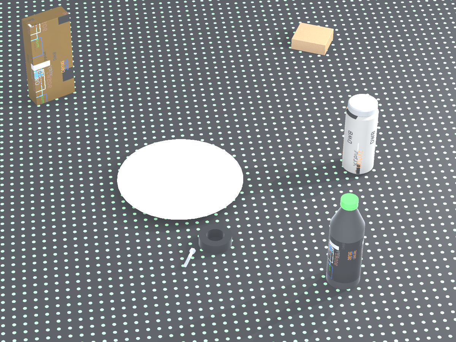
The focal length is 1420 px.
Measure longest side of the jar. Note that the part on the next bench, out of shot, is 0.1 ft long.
about 0.5 ft

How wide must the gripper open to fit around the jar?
about 0.2 ft

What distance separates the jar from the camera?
about 8.6 ft

